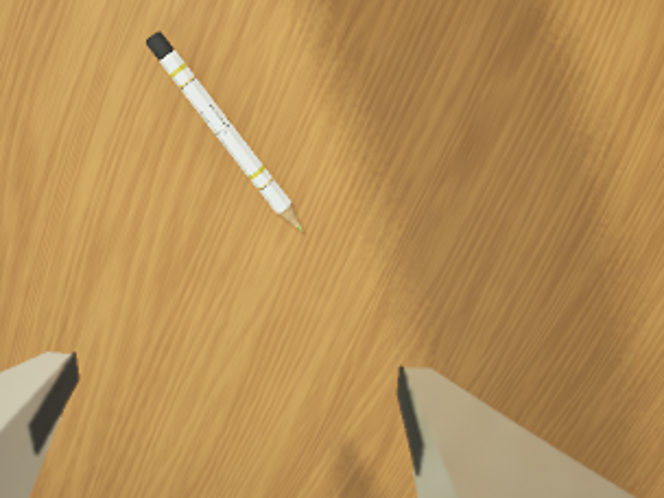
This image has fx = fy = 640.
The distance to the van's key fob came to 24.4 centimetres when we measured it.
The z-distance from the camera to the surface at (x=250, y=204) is 29.7 centimetres.
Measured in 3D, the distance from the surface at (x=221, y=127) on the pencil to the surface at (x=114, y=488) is 23 centimetres.
